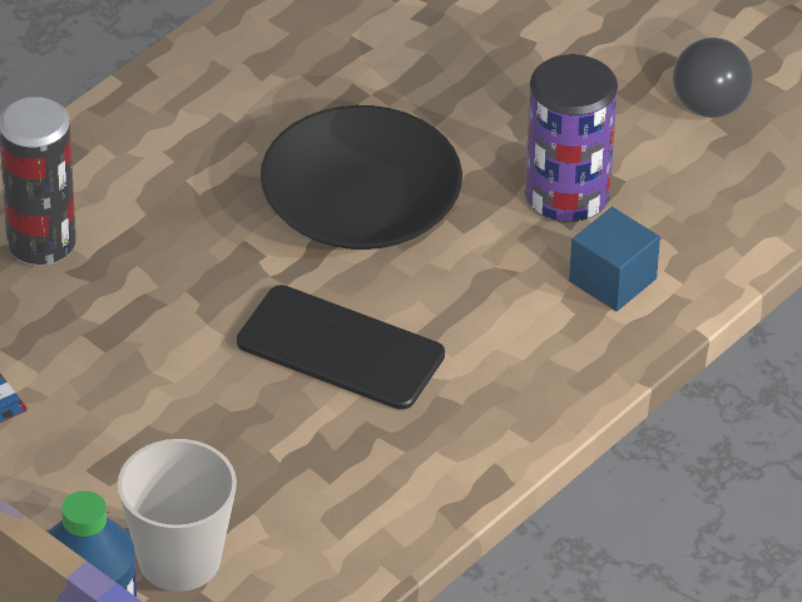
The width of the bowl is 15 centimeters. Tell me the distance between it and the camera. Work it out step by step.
Real span ≈ 15.0 cm (given)
Endpoints: (261, 177), (461, 177)
Apparent span = 461 − 261 = 200 px
Focal length ≈ 4420 px
Depth = focal length × real span ÷ apparent span = 4420 × 15.0 ÷ 200 = 331.5 cm
